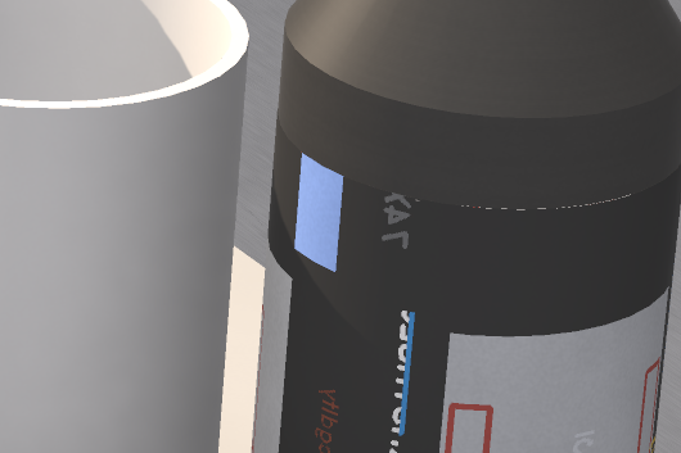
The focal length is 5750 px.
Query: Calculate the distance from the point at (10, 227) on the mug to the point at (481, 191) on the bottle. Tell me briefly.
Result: 8.8 cm or so.
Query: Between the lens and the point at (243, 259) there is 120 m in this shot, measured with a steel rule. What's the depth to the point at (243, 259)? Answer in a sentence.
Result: It looks closer to 115.6 cm, so I'd double-check that 120 m.
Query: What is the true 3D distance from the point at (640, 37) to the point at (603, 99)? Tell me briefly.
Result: roughly 1.5 cm
